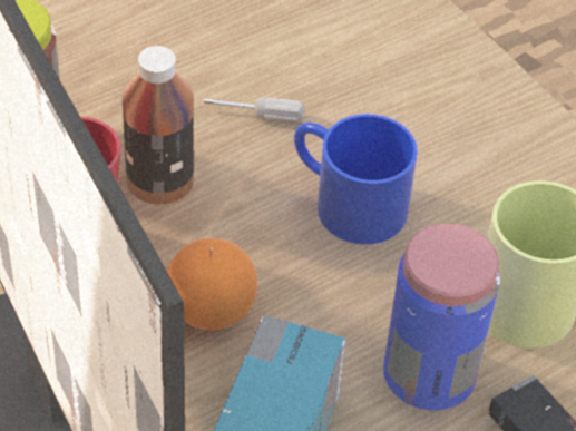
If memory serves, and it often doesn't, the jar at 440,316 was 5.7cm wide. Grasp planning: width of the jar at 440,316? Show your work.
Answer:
Distance ≈ 121.0 cm
Edges: (392, 307), (489, 326)
Size in the image = √((489 - 392)² + (326 - 307)²) = 99 px
Focal length ≈ 1610 px
Actual size = distance × size in the image / focal length = 121.0 × 99 / 1610 = 7.4 cm
